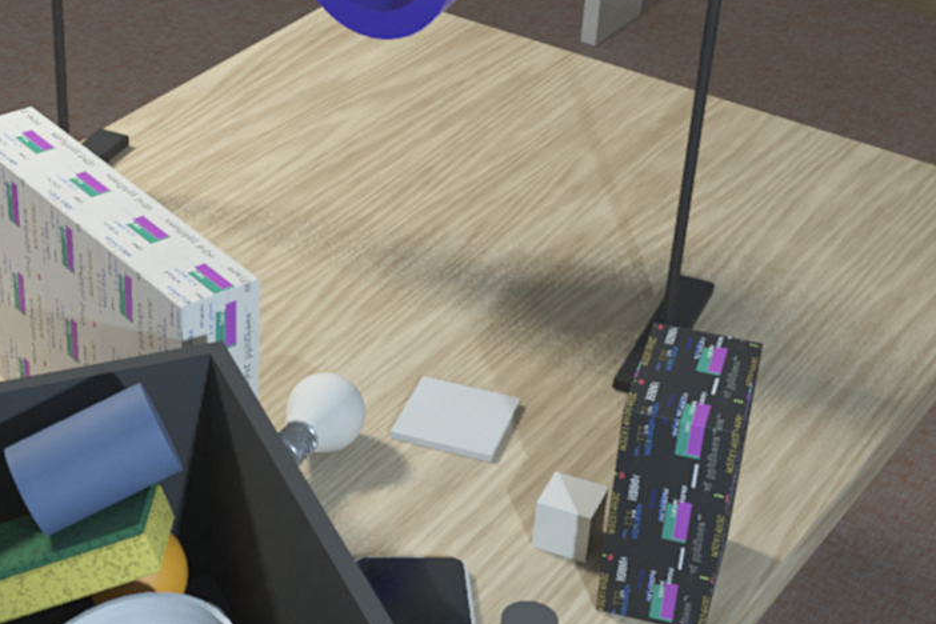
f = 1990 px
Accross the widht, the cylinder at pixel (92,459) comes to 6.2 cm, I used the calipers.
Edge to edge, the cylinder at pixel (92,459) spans 6.2 cm.
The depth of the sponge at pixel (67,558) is 125.5 cm.
